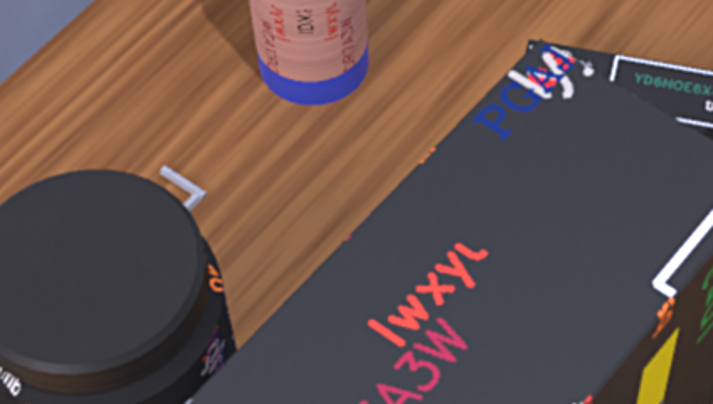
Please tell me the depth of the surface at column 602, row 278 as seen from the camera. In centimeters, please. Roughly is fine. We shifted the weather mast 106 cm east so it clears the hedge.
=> 37 cm
